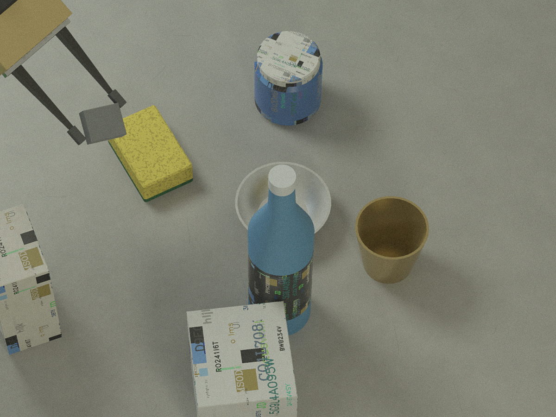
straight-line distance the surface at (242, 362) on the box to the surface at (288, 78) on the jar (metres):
0.4
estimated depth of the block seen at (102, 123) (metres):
2.03
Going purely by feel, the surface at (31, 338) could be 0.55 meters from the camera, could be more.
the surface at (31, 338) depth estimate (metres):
2.16
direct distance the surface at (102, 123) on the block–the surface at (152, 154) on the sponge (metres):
0.25
